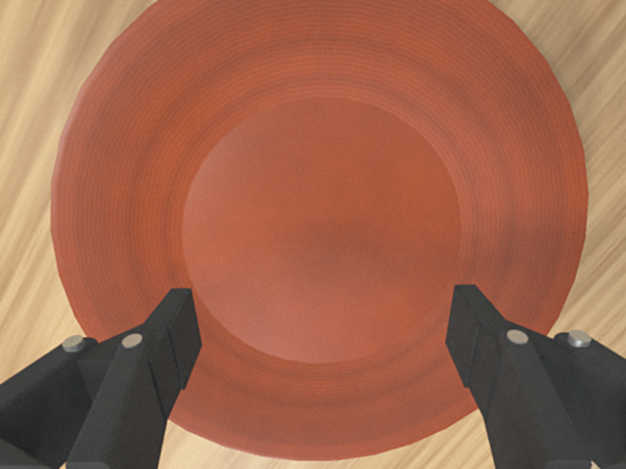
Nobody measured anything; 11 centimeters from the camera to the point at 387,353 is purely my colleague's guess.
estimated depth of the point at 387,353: 22.3 centimeters
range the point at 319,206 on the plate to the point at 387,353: 9.6 centimeters
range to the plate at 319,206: 19.6 centimeters
